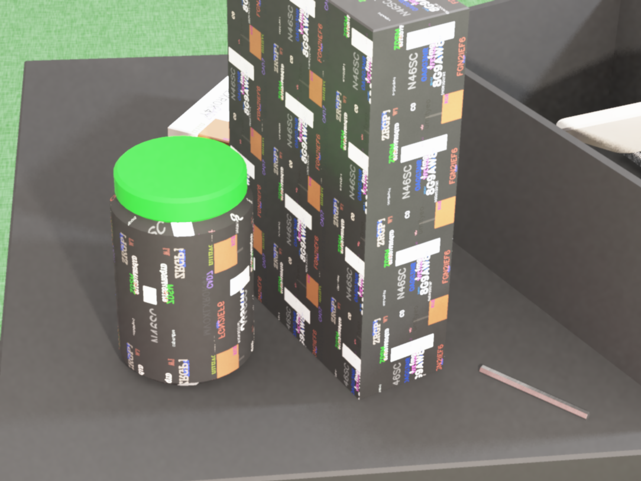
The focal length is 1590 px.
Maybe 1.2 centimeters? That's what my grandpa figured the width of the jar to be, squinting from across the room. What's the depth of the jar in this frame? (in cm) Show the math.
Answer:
Physical size: about 7.5 cm
Edges: (114, 261), (253, 259)
Size in pixels = sqrt((253 - 114)^2 + (261 - 259)^2) = 139 px
Depth = focal length * physical size / size in pixels = 1590 * 7.5 / 139 = 85.8 cm
